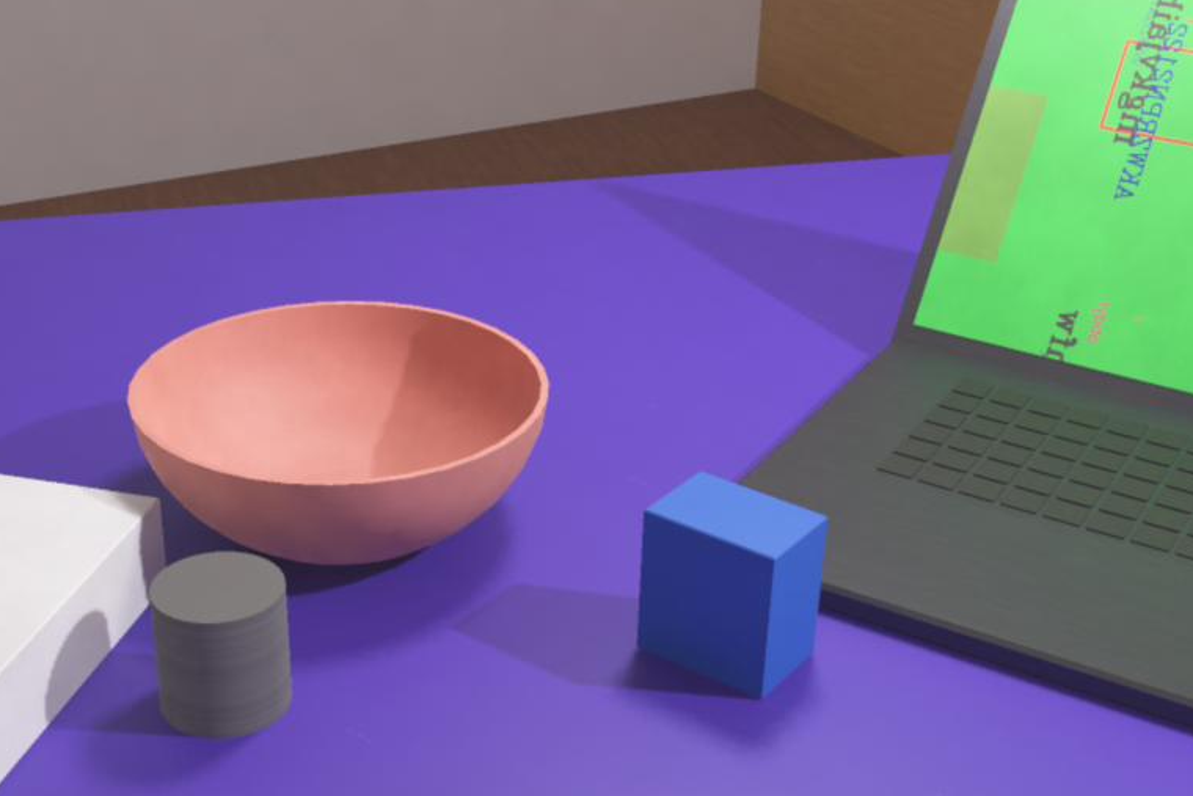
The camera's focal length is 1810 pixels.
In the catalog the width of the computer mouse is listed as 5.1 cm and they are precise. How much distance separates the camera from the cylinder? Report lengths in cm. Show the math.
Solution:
Real span ≈ 4.5 cm
Opposite edges: (156, 649), (287, 640)
Span in the image = √((287 - 156)² + (649 - 640)²) = 131 px
Distance from the camera = focal length × real span / span in the image = 1810 × 4.5 / 131 = 62.2 cm
